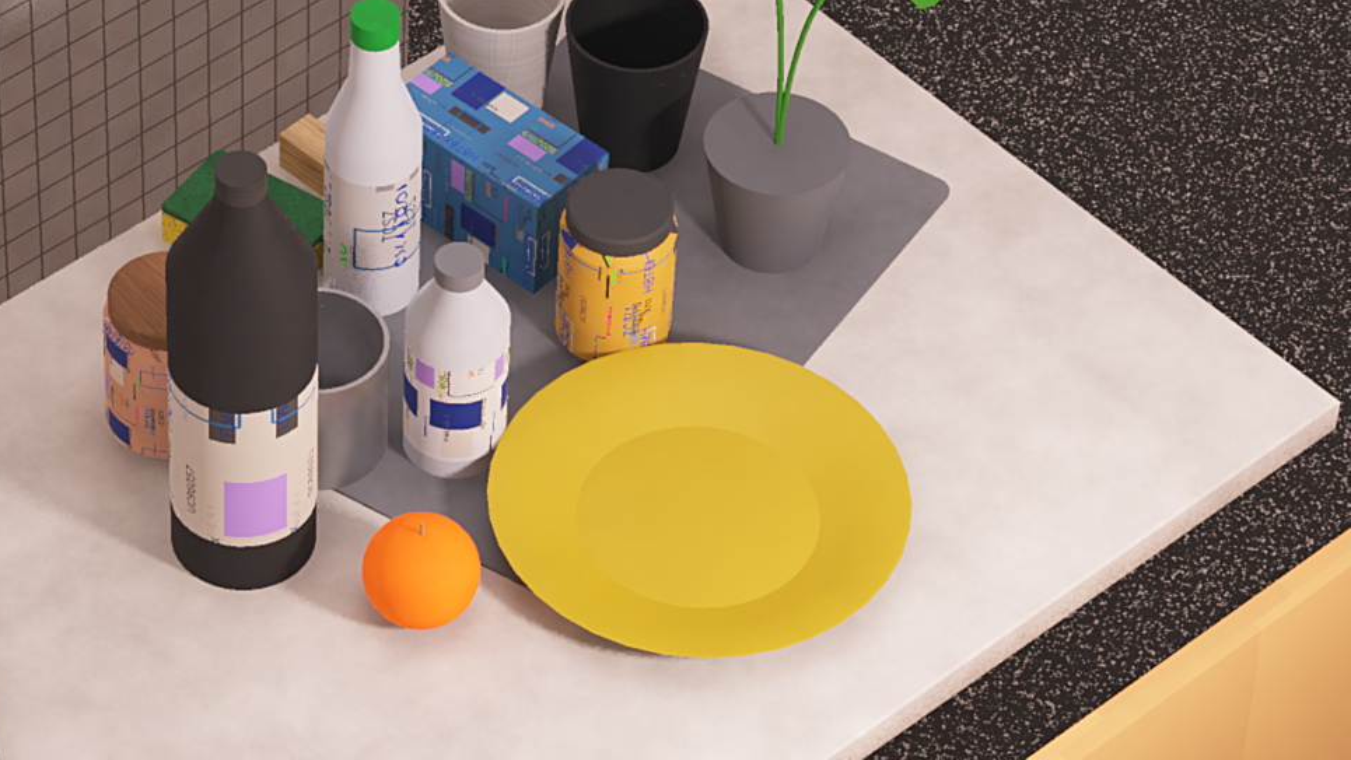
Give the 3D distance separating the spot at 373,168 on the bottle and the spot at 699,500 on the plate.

28 centimeters

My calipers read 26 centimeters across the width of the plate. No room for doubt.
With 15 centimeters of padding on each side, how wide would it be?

56 centimeters

